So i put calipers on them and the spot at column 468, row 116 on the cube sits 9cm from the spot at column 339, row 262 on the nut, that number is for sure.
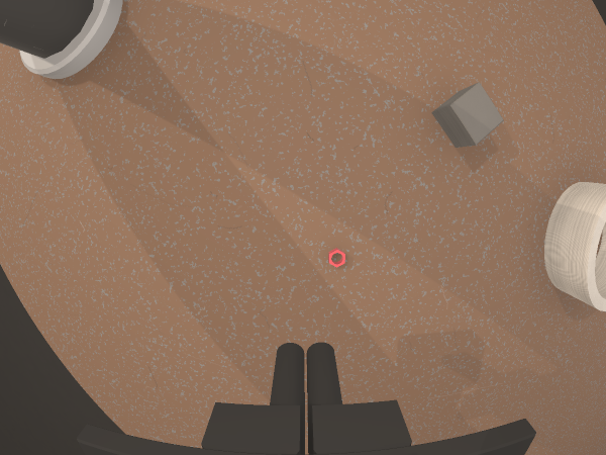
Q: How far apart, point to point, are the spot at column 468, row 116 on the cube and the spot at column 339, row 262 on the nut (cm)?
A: 9
